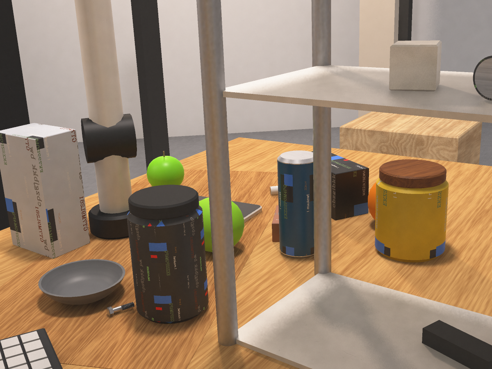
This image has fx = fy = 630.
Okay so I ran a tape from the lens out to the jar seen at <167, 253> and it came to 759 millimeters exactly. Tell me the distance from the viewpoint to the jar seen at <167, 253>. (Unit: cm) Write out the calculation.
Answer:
Distance from the camera ≈ 75.9 cm (your figure)
There's nothing to calculate: the depth is 75.9 cm.
